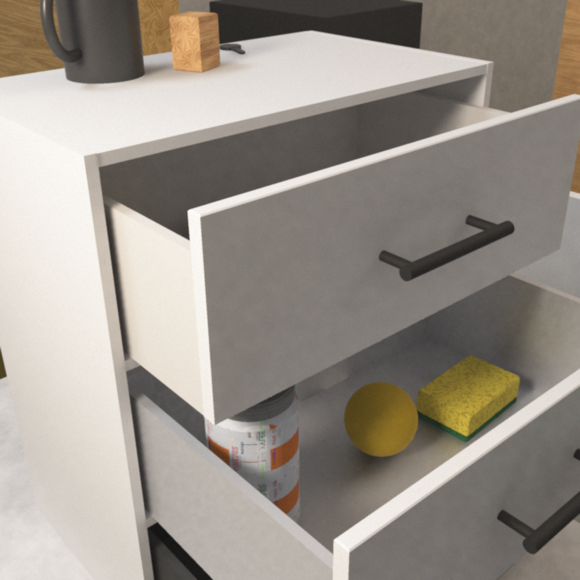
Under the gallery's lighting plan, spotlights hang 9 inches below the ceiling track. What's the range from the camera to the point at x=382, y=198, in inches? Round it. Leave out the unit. 20
